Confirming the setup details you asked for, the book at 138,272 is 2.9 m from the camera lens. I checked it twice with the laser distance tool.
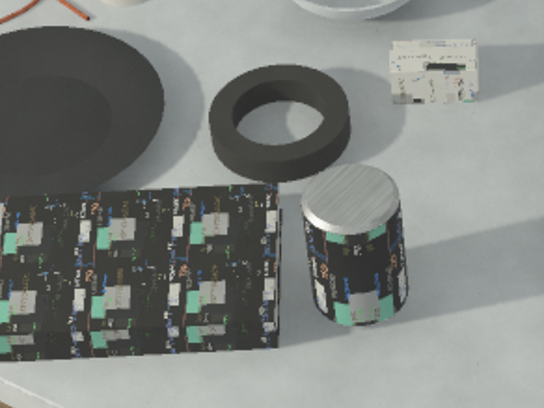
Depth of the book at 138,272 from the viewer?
2.9 m

